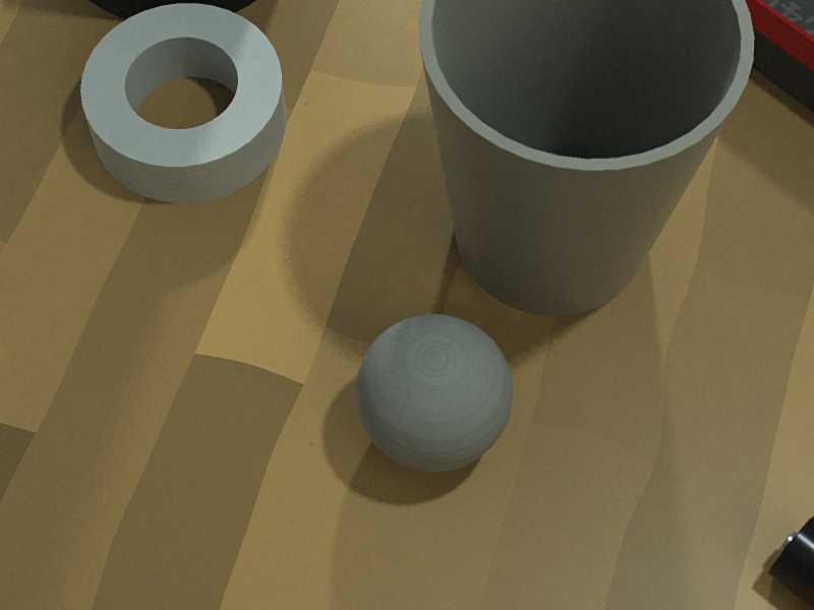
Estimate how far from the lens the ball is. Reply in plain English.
The camera is 14.4 inches from the ball.
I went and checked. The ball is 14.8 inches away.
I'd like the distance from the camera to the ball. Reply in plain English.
That's 14.8 inches.
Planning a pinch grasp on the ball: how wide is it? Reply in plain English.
1.6 inches
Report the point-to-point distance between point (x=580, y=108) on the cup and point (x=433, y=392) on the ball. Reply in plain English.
Straight line: 4.2 inches.
